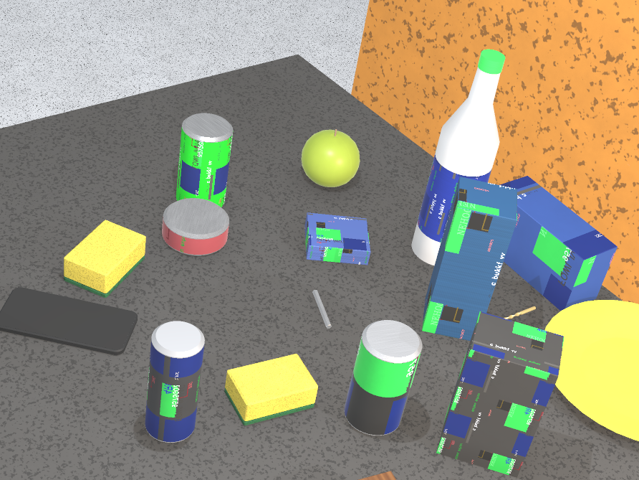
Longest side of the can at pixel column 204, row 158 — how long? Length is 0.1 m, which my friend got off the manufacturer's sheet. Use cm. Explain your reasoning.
True size = 10.0 cm (your figure)
Answer: 10.0 cm
